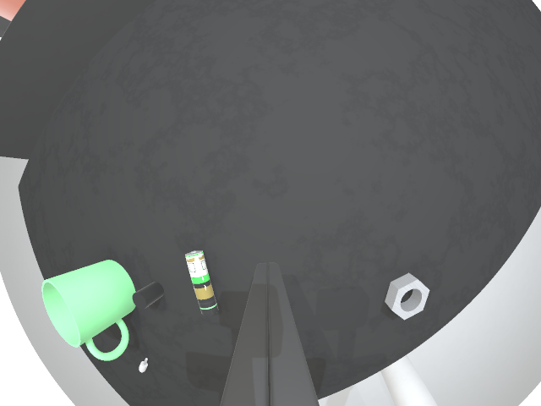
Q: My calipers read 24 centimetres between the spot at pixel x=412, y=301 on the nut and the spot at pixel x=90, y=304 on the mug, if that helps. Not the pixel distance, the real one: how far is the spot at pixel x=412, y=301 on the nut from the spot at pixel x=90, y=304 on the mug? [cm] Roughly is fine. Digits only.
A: 24
